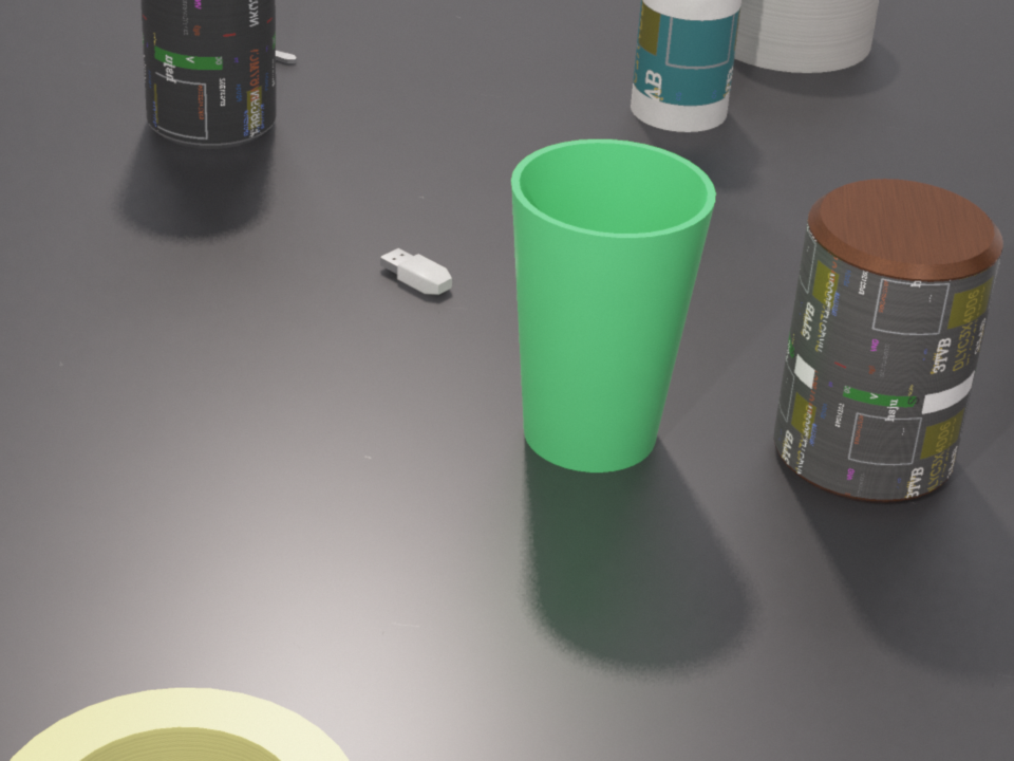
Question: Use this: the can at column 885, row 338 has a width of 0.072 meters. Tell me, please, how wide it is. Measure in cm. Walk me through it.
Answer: Actual size ≈ 7.2 cm (your figure)
No estimate is needed, so the answer is 7.2 cm.
